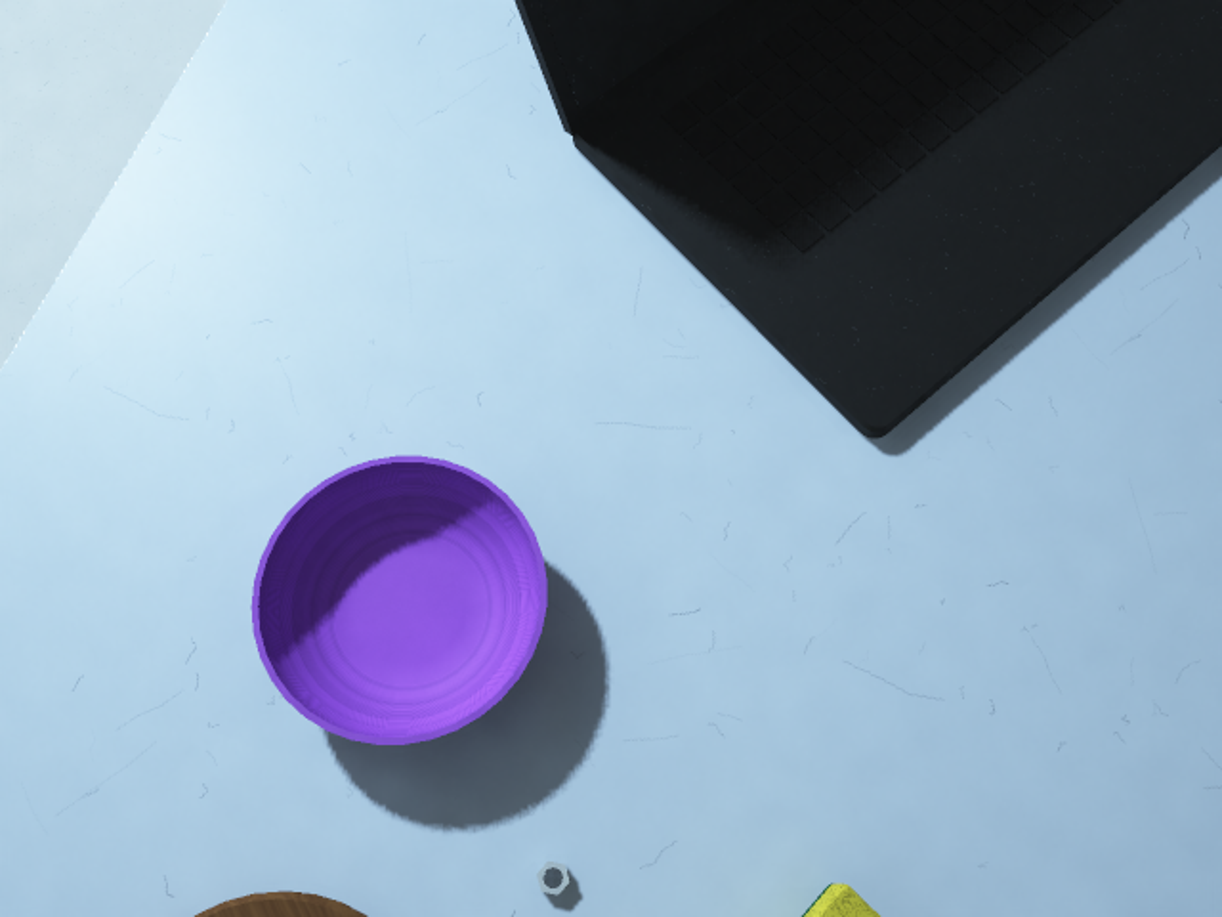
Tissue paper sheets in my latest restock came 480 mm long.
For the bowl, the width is 130 mm.
